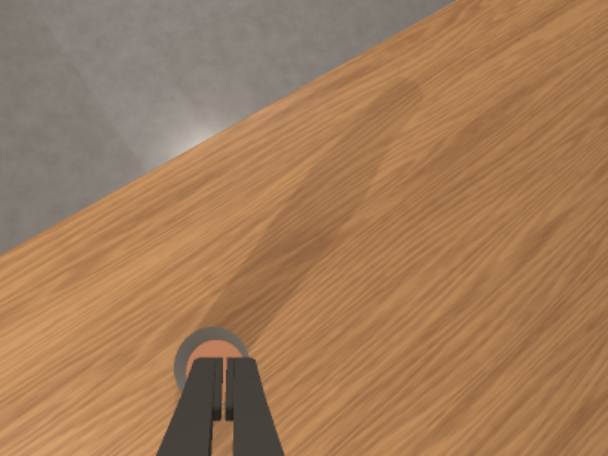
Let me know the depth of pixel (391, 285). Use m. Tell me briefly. 0.386 m or so.
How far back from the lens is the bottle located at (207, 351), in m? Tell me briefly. Looks like 0.194 m.
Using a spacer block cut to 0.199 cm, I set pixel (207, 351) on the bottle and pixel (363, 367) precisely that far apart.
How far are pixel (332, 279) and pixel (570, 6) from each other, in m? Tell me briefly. Looks like 0.502 m.
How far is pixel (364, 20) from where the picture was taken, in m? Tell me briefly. Pixel (364, 20) sits about 1.684 m away.
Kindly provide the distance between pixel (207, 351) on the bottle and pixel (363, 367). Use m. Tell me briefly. About 0.199 m, going by the photo. Is 0.199 cm a typo?
